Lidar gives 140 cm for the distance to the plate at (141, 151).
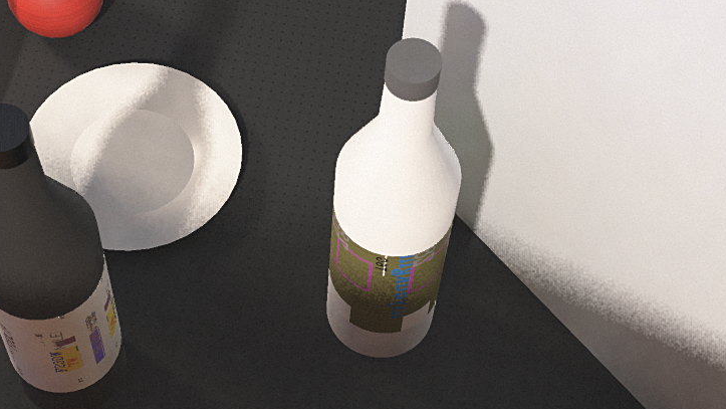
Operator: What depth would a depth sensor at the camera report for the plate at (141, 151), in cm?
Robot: 140 cm
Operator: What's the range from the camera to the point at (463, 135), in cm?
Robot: 128.5 cm
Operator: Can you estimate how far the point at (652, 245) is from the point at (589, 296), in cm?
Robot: 14.1 cm
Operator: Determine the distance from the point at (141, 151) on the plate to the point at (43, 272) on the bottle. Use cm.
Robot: 36.3 cm
